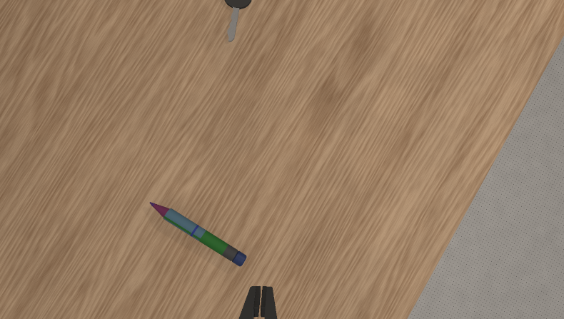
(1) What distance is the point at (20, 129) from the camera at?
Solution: 10 in
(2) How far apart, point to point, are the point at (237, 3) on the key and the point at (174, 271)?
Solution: 9 in
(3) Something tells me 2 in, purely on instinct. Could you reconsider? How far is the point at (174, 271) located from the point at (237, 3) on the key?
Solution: 9 in
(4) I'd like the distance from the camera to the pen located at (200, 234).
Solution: 10 in
